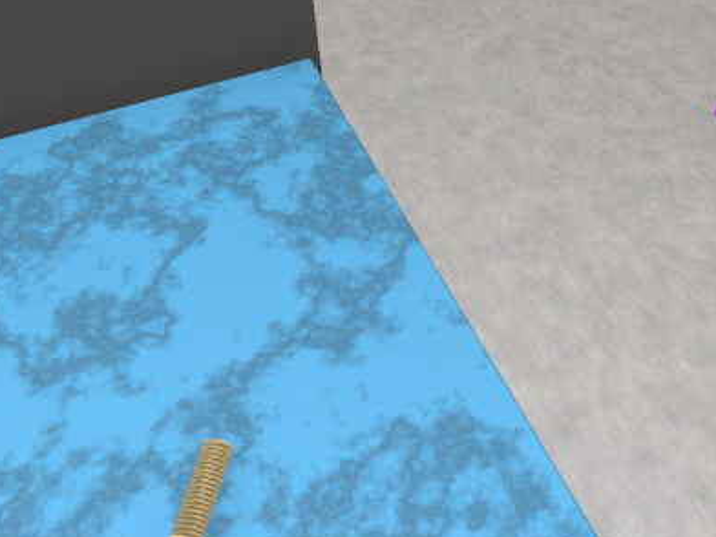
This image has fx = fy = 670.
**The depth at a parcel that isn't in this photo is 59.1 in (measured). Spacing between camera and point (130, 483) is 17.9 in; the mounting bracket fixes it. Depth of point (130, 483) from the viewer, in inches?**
17.9 in

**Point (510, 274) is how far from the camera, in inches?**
About 58.6 in

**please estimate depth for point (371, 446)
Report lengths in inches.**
About 18.1 in

